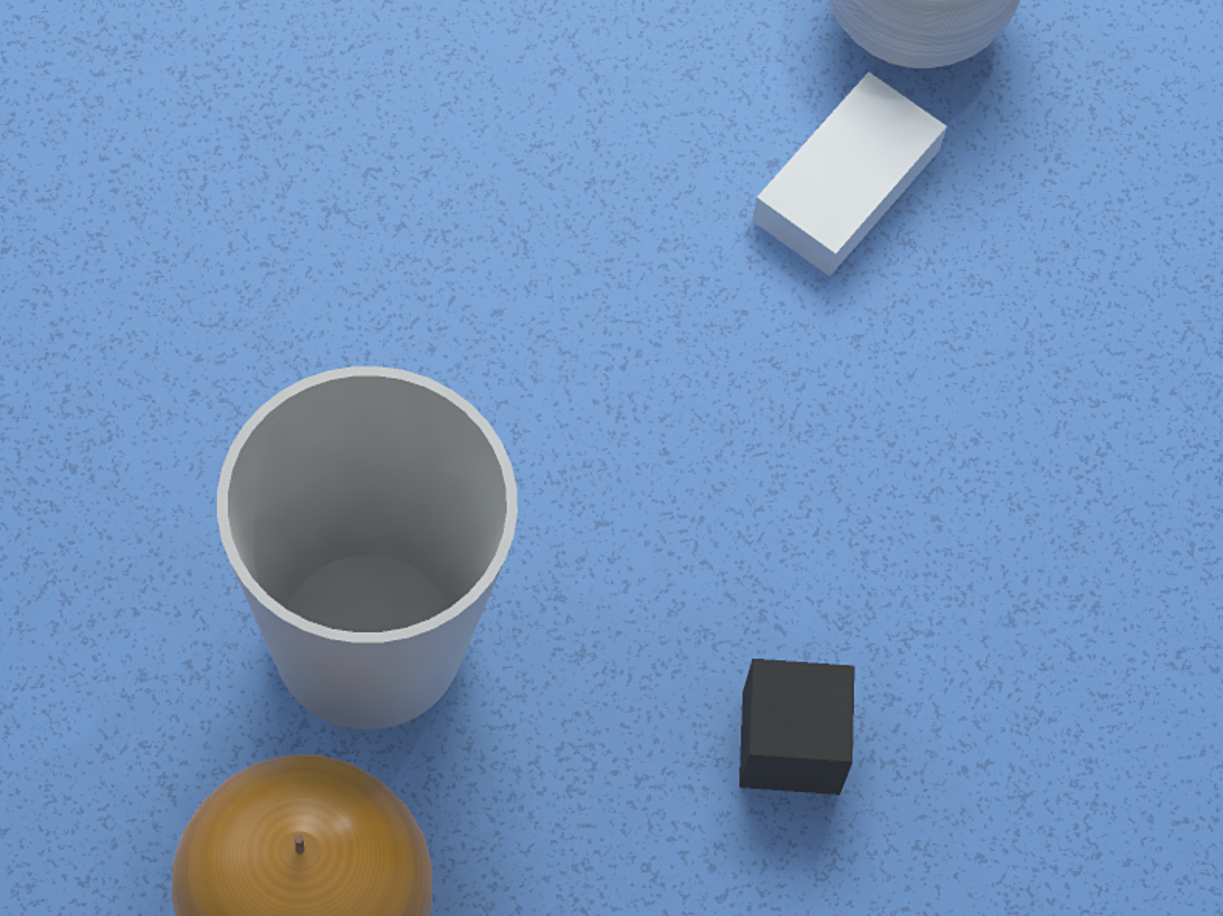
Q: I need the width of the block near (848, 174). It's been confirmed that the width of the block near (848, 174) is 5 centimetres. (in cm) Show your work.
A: True size ≈ 5.0 cm (given)
There's nothing to calculate: the width is 5.0 cm.
